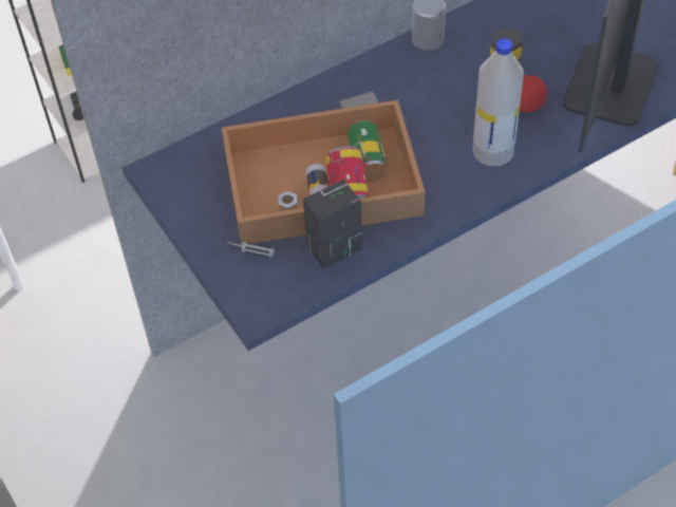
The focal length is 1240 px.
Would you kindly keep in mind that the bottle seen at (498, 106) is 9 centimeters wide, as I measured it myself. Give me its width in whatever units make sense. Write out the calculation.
True size = 9.0 cm (from the question)
There's nothing to calculate: the width is 9.0 cm.
